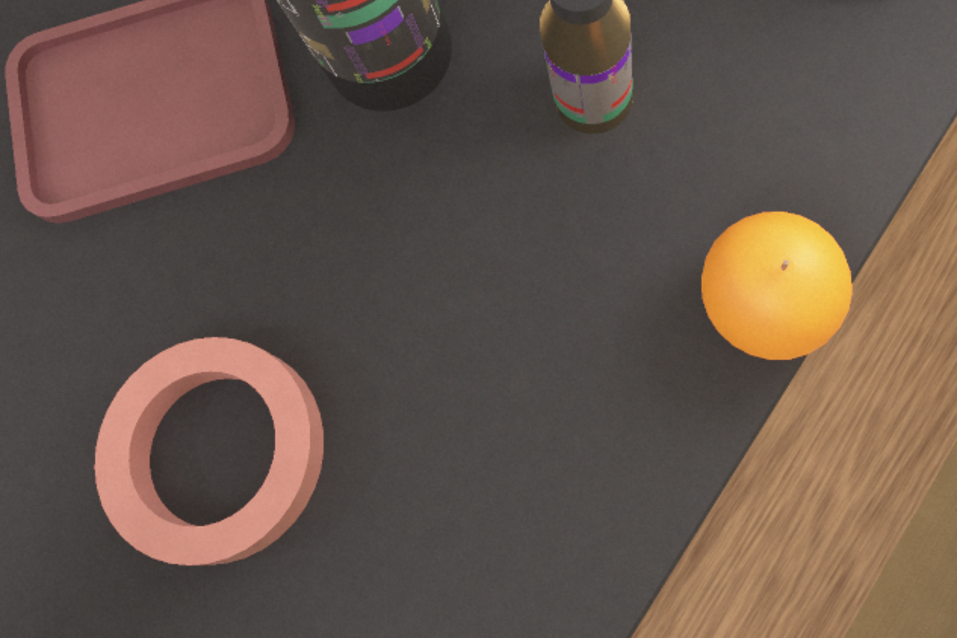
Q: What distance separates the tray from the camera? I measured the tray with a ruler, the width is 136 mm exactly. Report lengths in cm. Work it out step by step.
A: True size = 13.6 cm (given)
Opposite edges: (13, 138), (281, 59)
Size in the image = √((281 − 13)² + (138 − 59)²) = 279 px
Focal length ≈ 1060 px
Depth = focal length × true size / size in the image = 1060 × 13.6 / 279 = 51.7 cm
